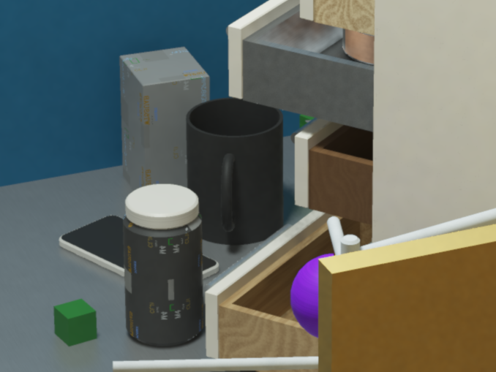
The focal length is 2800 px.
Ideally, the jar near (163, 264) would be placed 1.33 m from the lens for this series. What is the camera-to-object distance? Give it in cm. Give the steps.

Physical size ~ 14.2 cm
Opposite edges: (161, 184), (165, 345)
Apparent size = sqrt((165 - 161)**2 + (345 - 184)**2) = 161 px
Depth = focal length * physical size / apparent size = 2800 * 14.2 / 161 = 247.0 cm
